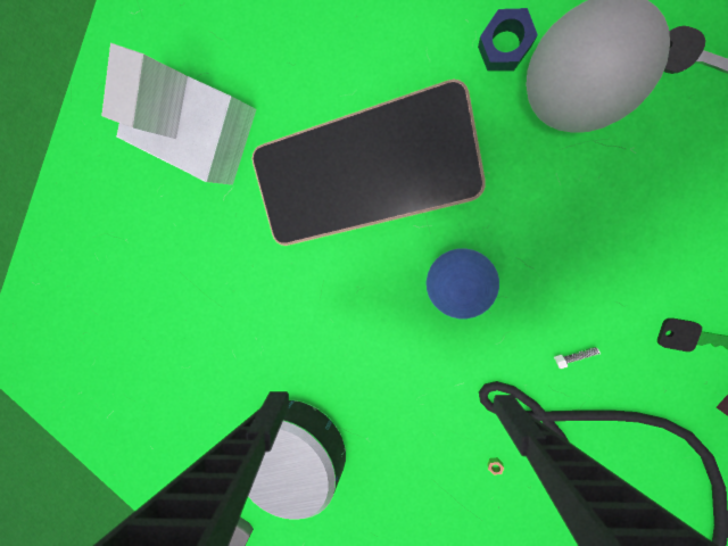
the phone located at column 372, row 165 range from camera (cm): 21.5
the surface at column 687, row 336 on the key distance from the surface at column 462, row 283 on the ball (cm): 14.1
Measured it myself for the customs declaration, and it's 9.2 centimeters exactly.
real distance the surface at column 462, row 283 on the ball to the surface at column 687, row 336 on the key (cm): 9.2
